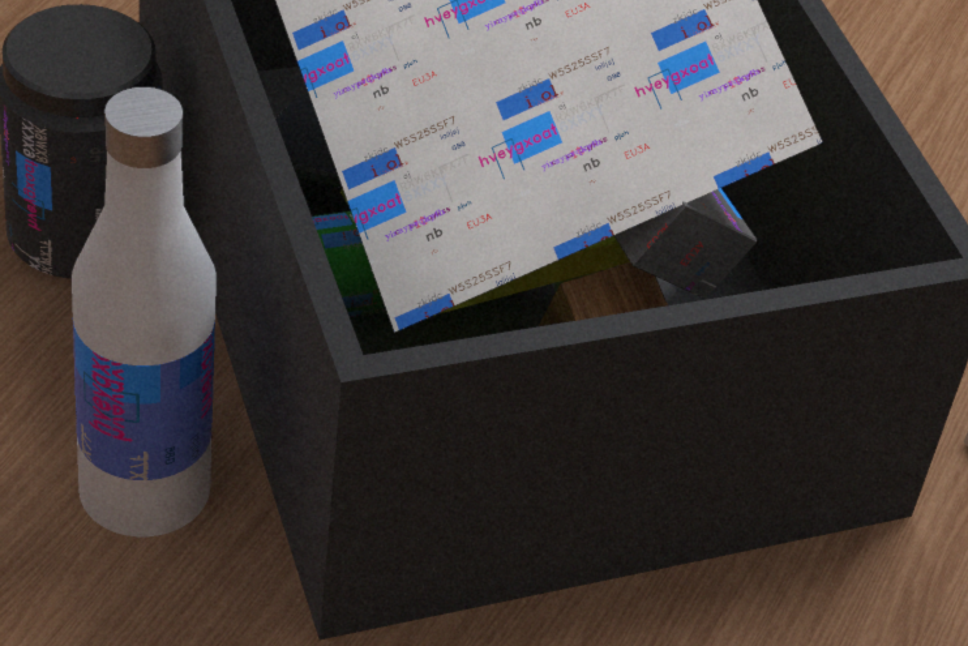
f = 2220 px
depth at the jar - 1.054 m
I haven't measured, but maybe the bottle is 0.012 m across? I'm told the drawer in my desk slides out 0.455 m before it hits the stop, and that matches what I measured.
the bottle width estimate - 0.058 m
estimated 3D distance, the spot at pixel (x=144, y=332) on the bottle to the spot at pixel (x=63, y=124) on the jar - 0.171 m
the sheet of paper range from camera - 1.046 m
